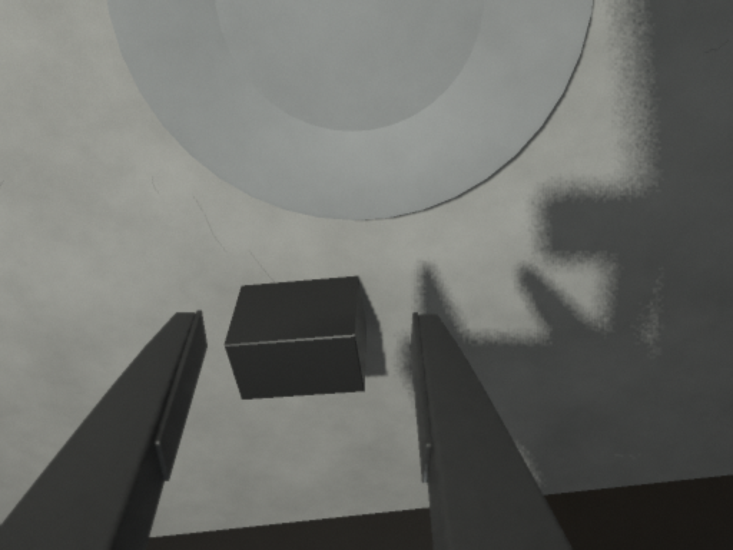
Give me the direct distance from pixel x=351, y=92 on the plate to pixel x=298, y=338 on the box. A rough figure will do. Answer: around 5 in
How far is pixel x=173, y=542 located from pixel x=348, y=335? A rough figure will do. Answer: around 18 in
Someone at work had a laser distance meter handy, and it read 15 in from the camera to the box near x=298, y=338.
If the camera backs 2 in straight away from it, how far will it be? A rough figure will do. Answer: 17 in
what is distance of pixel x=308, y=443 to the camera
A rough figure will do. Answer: around 20 in
